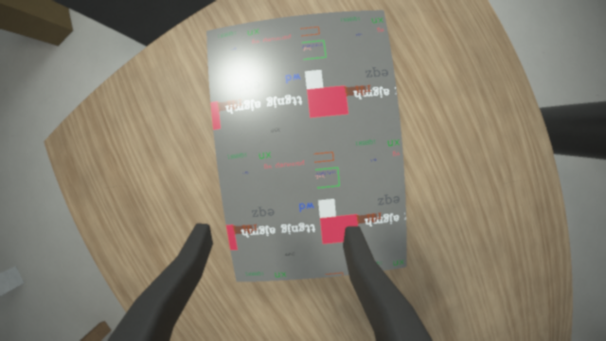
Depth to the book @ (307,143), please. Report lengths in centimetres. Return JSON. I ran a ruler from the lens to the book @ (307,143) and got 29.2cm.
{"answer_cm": 29.2}
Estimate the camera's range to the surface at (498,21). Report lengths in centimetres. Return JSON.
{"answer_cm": 28.3}
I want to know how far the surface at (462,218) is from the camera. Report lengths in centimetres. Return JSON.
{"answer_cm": 31.3}
